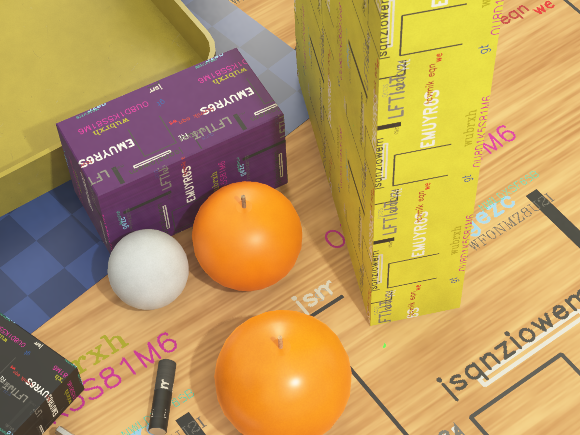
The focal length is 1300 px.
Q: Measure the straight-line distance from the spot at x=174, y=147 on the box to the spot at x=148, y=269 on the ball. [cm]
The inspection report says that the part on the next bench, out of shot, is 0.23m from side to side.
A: 7.4 centimeters.
